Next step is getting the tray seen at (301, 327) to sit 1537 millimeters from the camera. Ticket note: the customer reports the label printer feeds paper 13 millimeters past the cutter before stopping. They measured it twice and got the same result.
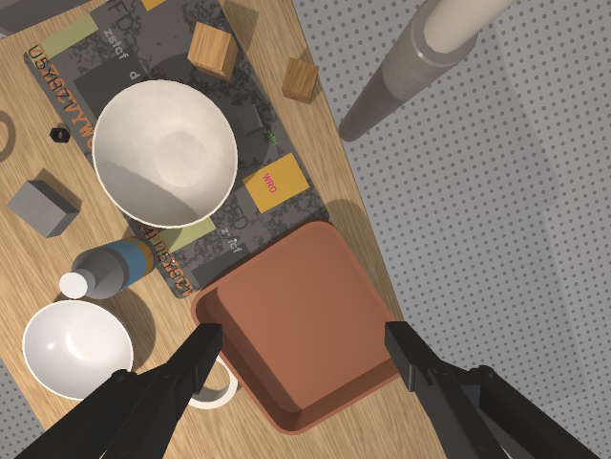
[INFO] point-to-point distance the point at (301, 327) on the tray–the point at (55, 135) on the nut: 451 millimeters
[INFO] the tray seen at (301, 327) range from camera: 471 millimeters
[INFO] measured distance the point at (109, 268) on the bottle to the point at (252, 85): 299 millimeters
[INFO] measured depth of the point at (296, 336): 473 millimeters
